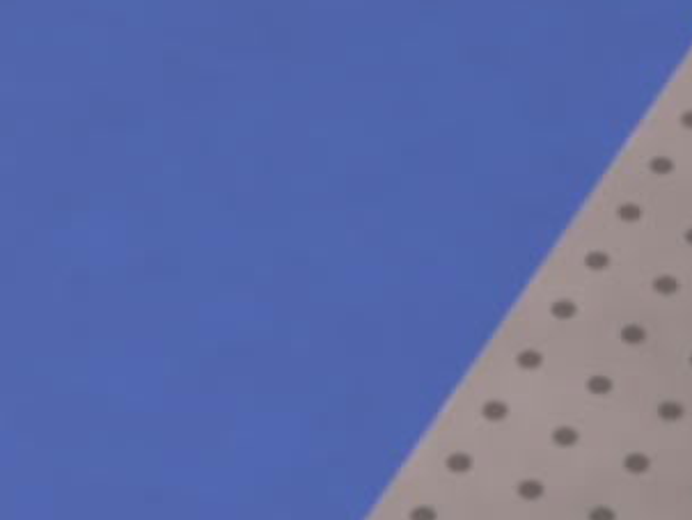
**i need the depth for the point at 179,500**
228.8cm

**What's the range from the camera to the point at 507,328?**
110cm

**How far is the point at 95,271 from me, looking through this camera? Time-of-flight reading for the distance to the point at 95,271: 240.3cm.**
240.3cm

